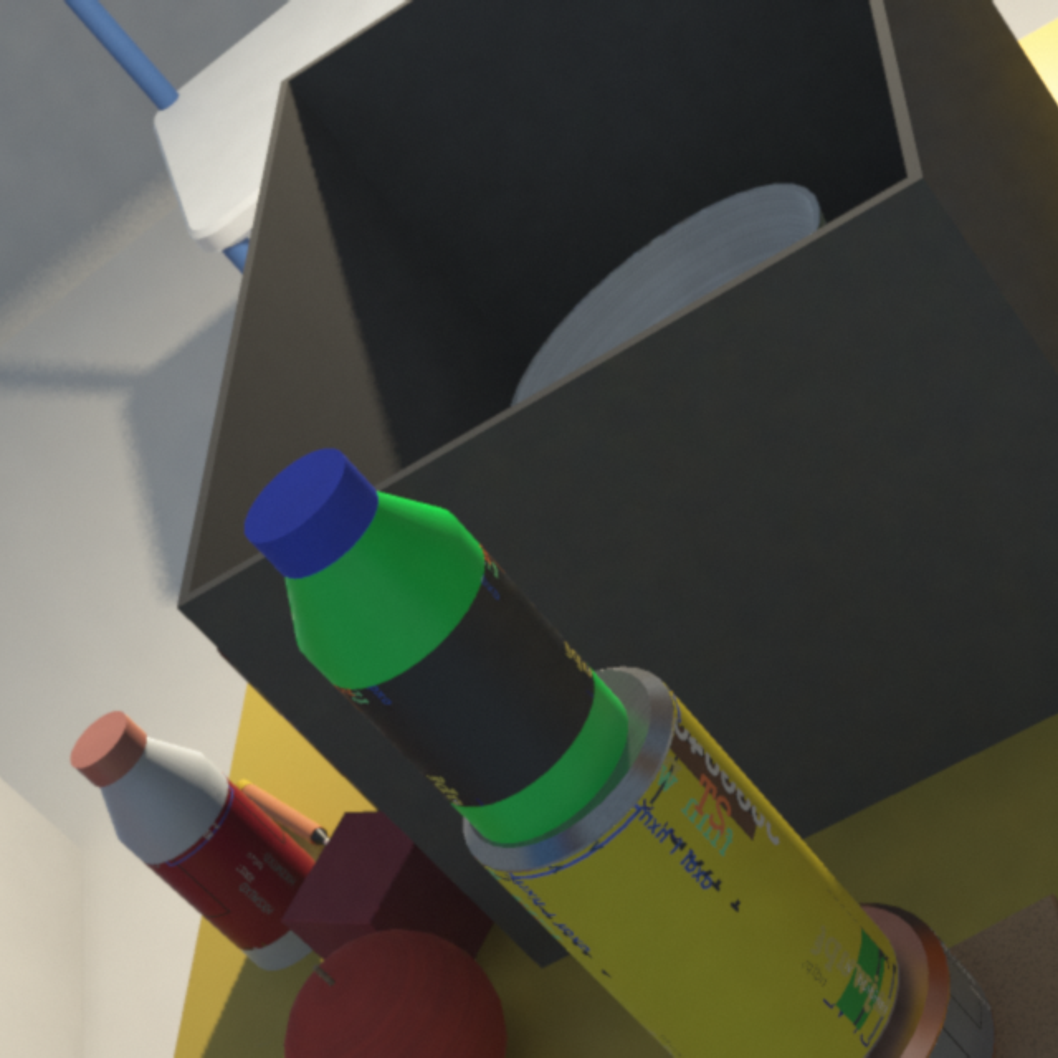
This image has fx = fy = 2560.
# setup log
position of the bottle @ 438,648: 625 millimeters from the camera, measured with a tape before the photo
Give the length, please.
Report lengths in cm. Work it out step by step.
Distance ≈ 62.5 cm (as stated)
Opposite edges: (274, 478), (589, 800)
Size in the image = √((589 - 274)² + (800 - 478)²) = 450 px
True size = distance · size in the image / focal length = 62.5 · 450 / 2560 = 11.0 cm
